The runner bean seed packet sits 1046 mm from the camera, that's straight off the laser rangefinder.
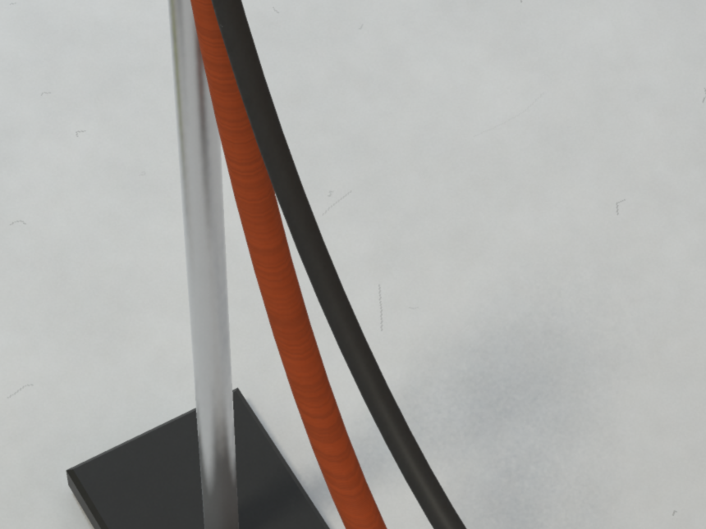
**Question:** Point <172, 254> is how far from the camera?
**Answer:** Maybe 1023 mm.

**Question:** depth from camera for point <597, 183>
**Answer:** Roughly 1045 mm.

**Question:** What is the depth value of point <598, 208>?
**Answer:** It's 1038 mm away.

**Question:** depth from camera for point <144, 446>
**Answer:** Somewhere near 957 mm.

